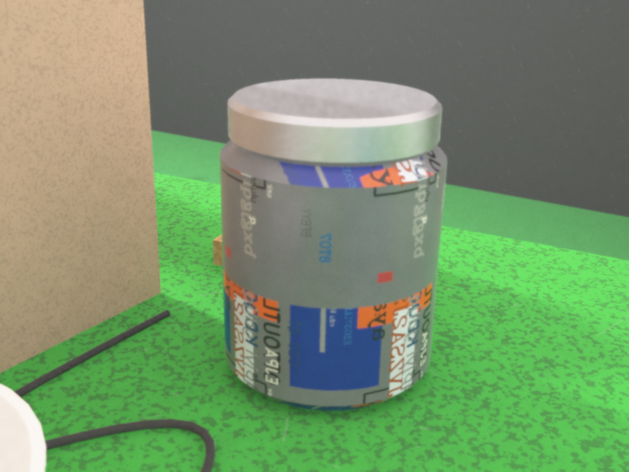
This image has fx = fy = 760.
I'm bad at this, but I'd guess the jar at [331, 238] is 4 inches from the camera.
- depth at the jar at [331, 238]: 9.3 inches.
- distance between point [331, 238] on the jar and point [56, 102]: 4.7 inches.
